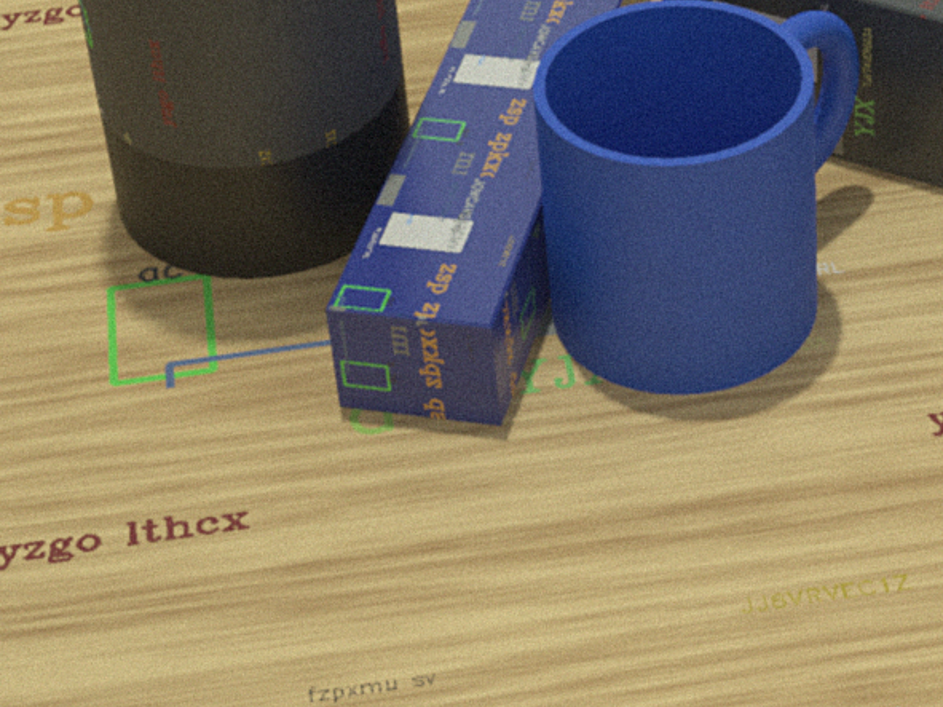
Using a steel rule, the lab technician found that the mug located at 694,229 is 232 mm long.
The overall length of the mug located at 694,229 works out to 232 mm.
